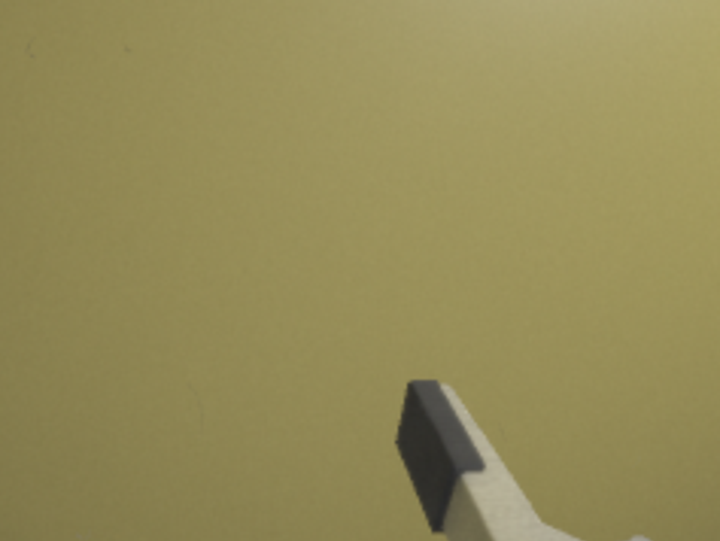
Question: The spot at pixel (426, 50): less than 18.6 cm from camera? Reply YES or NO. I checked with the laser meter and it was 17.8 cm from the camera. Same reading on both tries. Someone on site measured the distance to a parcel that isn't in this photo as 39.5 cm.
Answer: YES

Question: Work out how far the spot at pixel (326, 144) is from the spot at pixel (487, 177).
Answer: about 5.2 cm

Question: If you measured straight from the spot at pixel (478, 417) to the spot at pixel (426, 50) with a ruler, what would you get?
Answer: about 11.8 cm

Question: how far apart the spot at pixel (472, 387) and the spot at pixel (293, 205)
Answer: about 8.6 cm

